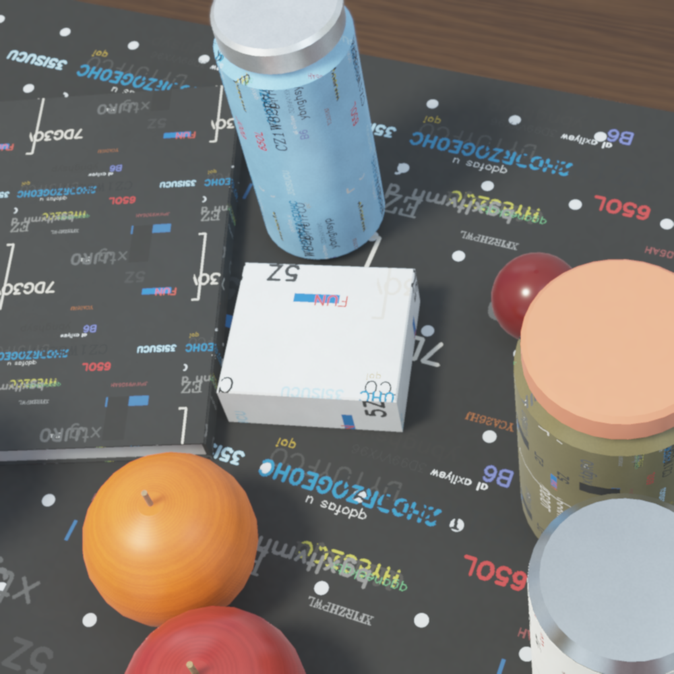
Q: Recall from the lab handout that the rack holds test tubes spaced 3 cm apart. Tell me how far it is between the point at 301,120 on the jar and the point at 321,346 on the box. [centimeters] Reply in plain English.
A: Straight-line distance, the point at 301,120 on the jar to the point at 321,346 on the box: 10.5 cm.
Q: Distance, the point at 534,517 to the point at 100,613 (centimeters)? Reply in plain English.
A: In the real scene, the point at 534,517 and the point at 100,613 are separated by 19.7 cm, point to point.
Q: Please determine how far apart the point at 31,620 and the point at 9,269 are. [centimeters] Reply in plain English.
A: Straight-line distance, the point at 31,620 to the point at 9,269: 18.9 cm.
